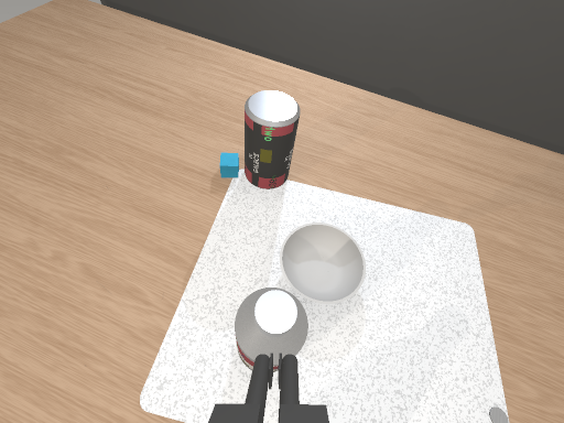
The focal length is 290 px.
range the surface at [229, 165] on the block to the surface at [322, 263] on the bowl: 18.5 cm.
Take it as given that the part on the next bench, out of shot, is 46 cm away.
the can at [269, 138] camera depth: 33.4 cm.
